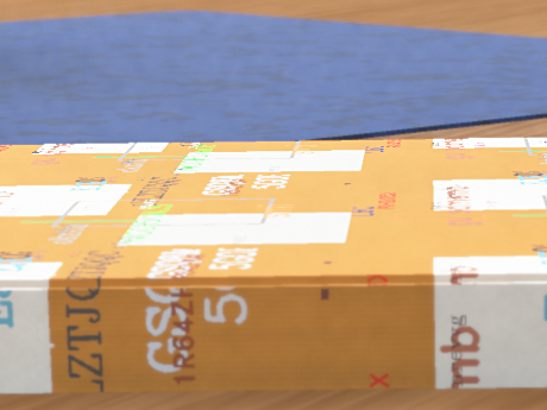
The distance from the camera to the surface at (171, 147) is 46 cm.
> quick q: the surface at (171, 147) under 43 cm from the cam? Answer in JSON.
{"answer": false}
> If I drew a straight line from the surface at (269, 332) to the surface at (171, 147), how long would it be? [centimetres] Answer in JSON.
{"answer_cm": 14.5}
